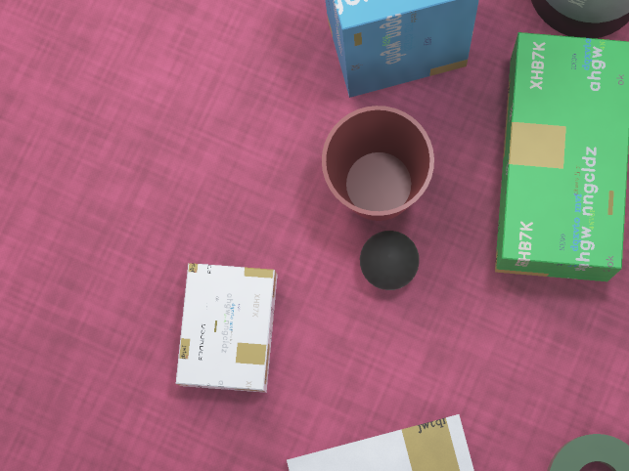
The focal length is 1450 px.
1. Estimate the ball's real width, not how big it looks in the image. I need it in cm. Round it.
4 cm.
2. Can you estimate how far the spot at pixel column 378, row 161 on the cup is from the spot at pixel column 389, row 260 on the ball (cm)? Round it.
9 cm.
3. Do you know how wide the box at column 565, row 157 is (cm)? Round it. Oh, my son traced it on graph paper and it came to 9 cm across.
9 cm.
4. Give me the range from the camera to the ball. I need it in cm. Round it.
107 cm.
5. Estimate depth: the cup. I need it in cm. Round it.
113 cm.
